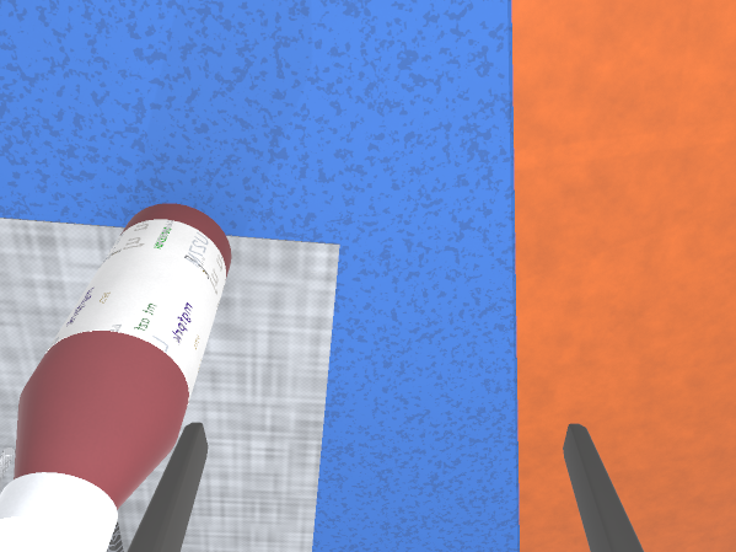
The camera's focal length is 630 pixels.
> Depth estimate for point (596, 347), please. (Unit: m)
~1.371 meters
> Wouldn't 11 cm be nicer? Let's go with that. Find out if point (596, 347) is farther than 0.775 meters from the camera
yes
